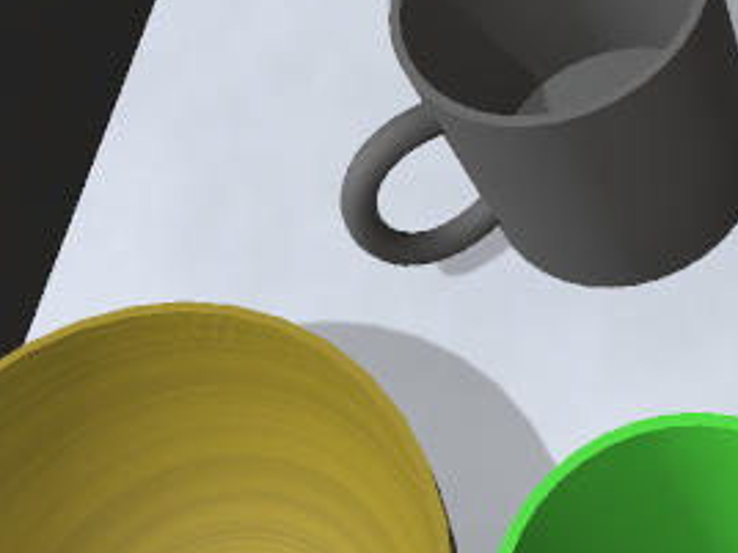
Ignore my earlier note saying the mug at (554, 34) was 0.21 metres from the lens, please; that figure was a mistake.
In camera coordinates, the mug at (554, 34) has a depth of 0.459 metres.
